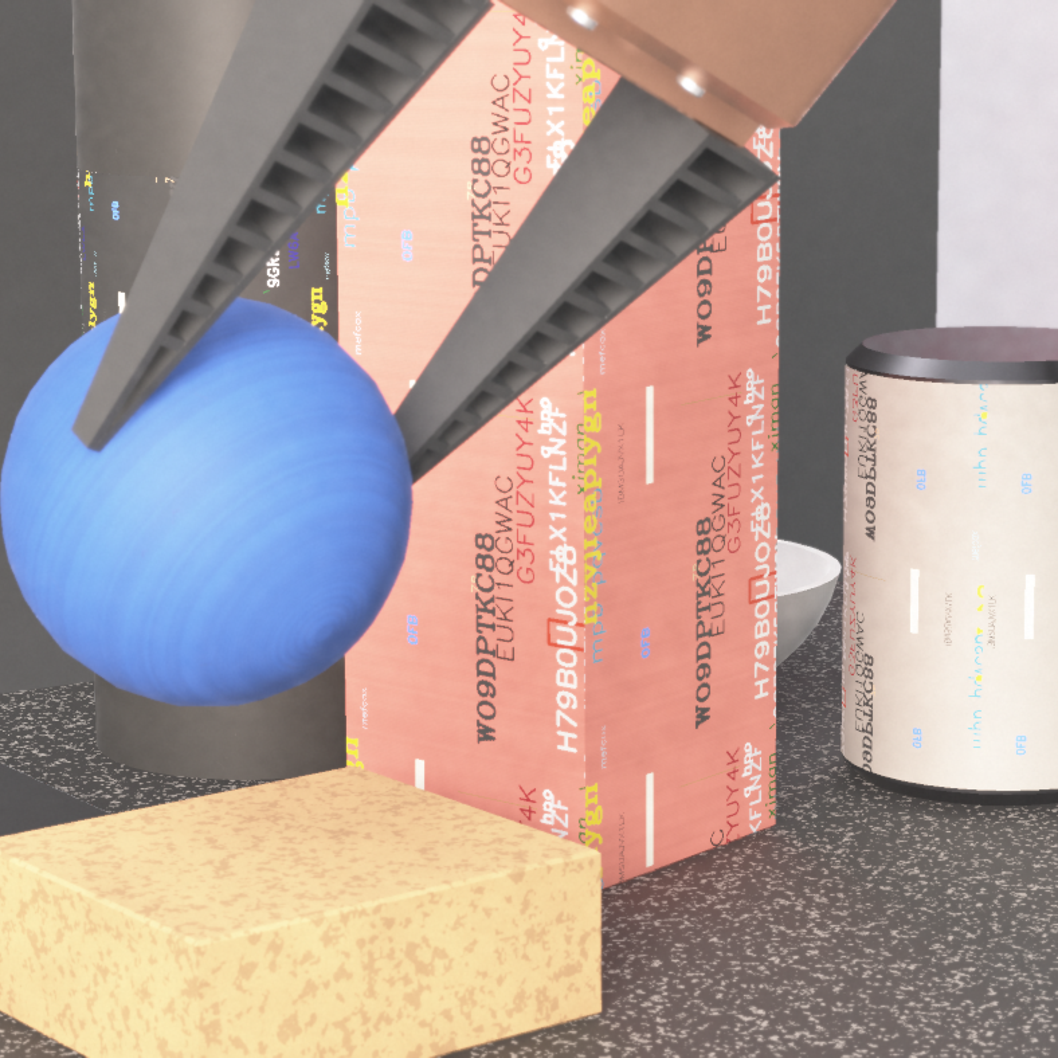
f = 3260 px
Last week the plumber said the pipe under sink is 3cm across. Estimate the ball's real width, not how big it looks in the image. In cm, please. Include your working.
Depth: about 51.5 cm
Edges: (3, 533), (411, 477)
Size in the image = sqrt((411 - 3)^2 + (533 - 477)^2) = 412 px
Actual size = depth * size in the image / focal length = 51.5 * 412 / 3260 = 6.5 cm
